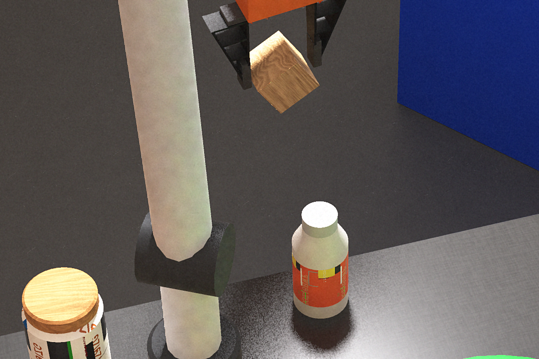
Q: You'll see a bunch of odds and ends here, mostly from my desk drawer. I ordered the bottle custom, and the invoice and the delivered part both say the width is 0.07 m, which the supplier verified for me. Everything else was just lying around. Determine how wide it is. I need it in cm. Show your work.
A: True span = 7.0 cm (given)
Answer: 7.0 cm
